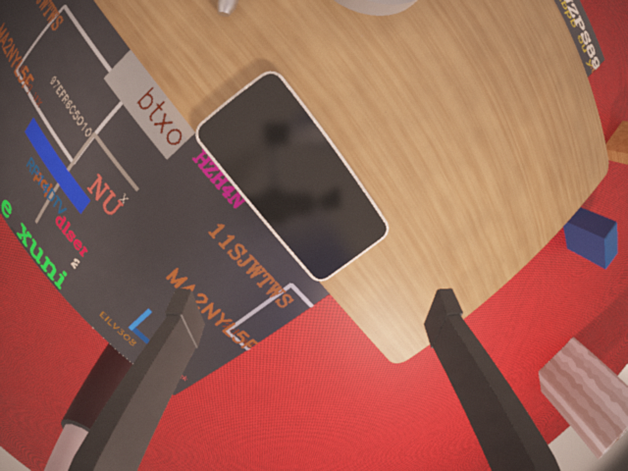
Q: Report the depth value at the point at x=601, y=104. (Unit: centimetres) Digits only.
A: 84.9
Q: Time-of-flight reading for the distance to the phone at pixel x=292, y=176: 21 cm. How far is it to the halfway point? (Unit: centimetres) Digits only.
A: 10.5
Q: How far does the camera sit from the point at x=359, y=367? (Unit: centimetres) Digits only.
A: 110
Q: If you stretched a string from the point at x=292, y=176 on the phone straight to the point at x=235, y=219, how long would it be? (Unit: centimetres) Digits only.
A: 5.6
